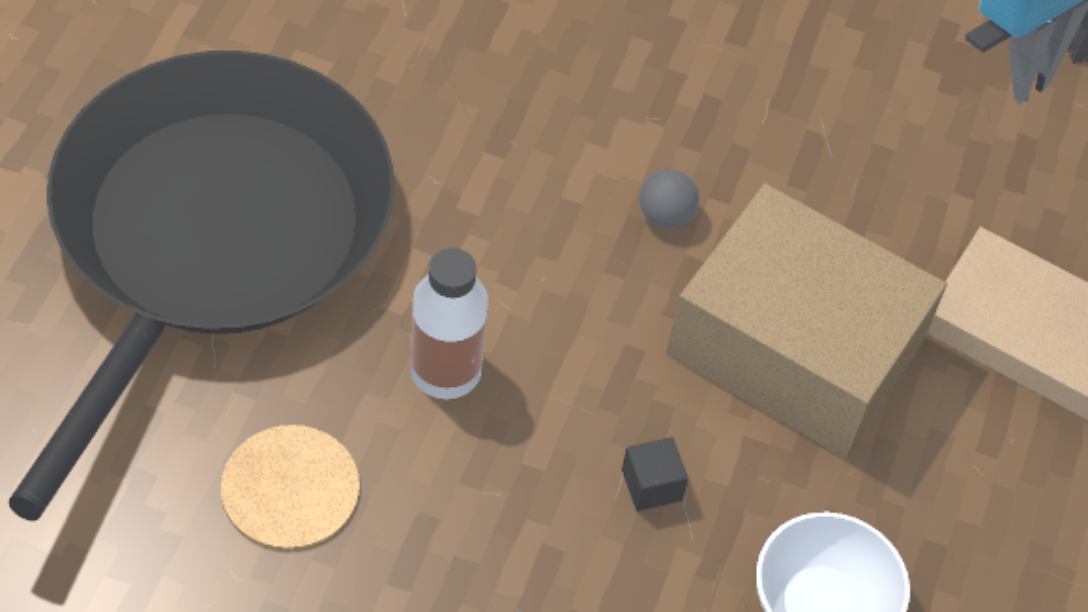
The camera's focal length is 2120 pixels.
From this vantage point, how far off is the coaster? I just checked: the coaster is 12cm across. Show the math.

Real size = 12.0 cm (given)
Edges: (221, 487), (358, 487)
Size in the image = 358 - 221 = 137 px
Depth = focal length · real size / size in the image = 2120 · 12.0 / 137 = 185.7 cm
